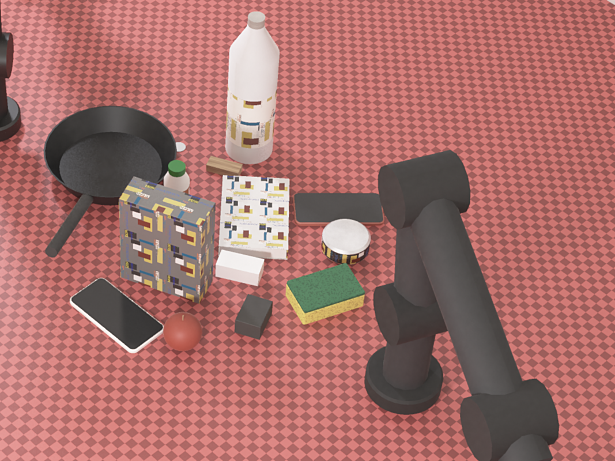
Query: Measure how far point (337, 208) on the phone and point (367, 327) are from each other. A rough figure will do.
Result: ~0.3 m
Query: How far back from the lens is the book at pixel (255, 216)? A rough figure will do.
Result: ~2.8 m
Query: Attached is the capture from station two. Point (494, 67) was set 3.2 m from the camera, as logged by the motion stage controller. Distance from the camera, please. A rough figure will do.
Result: 3.2 m
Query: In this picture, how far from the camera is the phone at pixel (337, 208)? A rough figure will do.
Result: ~2.9 m
